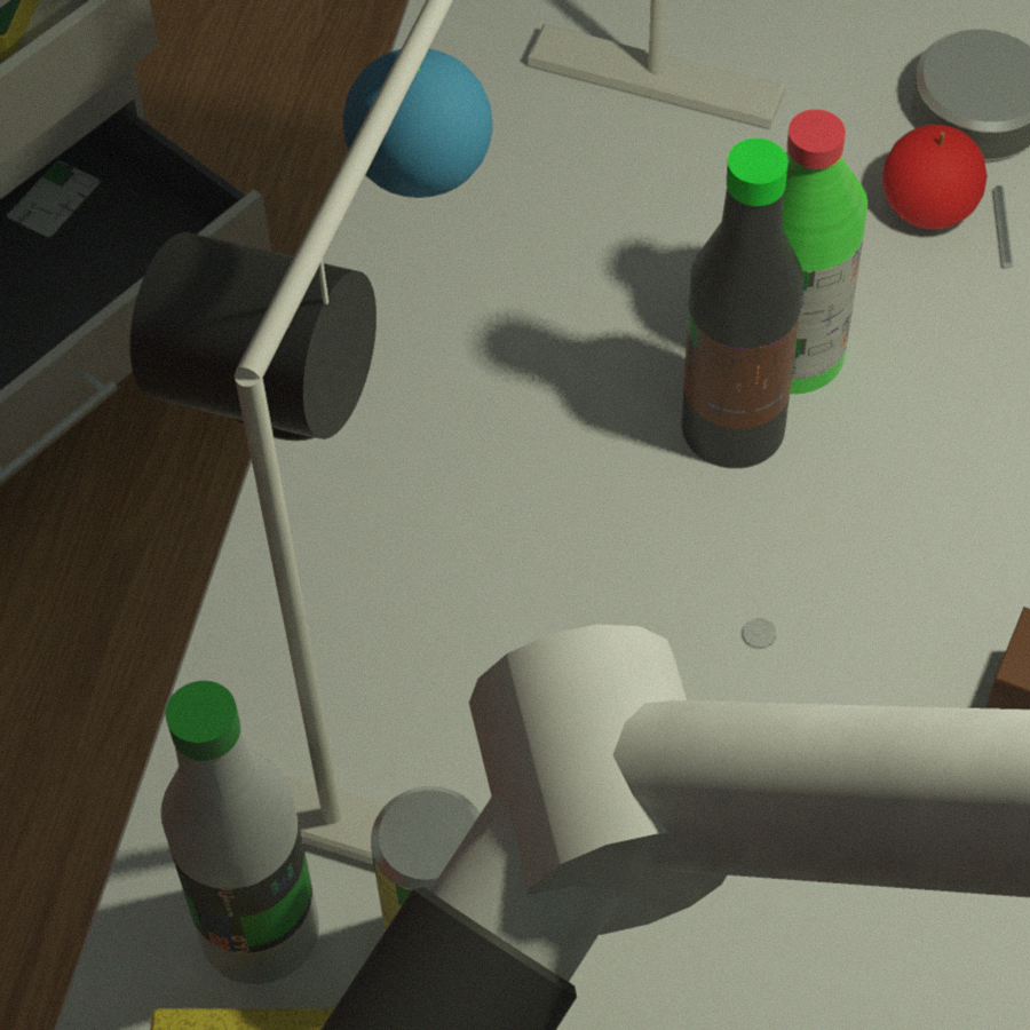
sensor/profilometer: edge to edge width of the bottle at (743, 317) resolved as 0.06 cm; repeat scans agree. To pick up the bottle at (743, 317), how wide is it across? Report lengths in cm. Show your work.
0.06 cm can't be right, so I'll go by the picture.
Depth ≈ 131.0 cm
Endpoints: (689, 299), (800, 307)
Size in the image = √((800 − 689)² + (307 − 299)²) = 111 px
Focal length ≈ 2490 px
Actual size = depth × size in the image / focal length = 131.0 × 111 / 2490 = 5.8 cm
